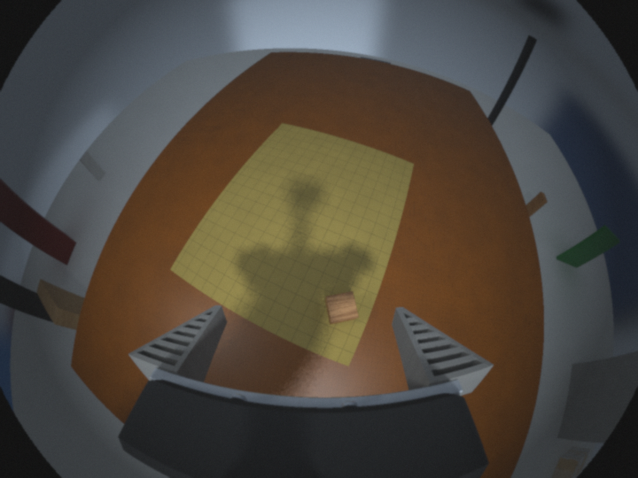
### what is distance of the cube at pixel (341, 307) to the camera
around 0.284 meters

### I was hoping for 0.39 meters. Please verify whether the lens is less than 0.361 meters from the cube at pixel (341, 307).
yep

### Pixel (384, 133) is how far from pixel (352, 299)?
around 0.439 meters

